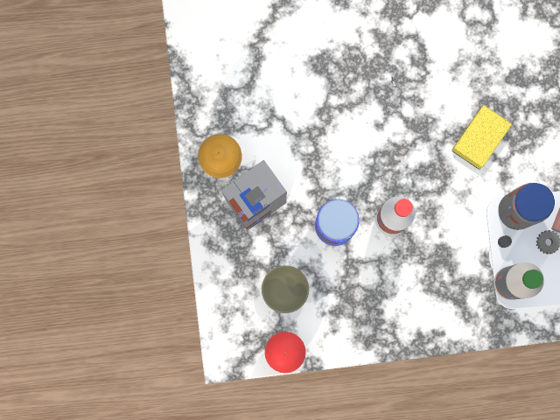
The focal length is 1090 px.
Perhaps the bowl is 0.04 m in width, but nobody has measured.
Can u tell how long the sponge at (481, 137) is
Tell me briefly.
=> around 0.11 m
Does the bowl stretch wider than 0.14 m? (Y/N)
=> N
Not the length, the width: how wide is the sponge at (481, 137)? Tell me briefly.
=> I'd estimate 0.07 m.
